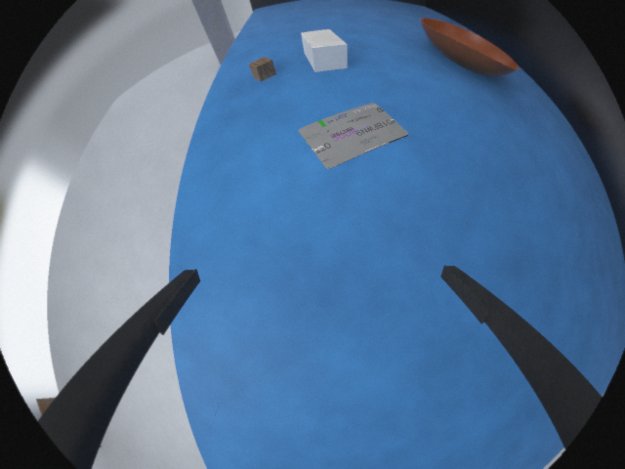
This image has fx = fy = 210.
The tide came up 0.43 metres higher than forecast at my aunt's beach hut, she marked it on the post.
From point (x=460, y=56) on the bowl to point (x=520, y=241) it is 0.286 metres.
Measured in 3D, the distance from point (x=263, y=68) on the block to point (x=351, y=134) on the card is 0.155 metres.
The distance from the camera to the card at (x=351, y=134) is 0.161 metres.
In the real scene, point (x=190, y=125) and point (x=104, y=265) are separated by 1.449 metres, point to point.
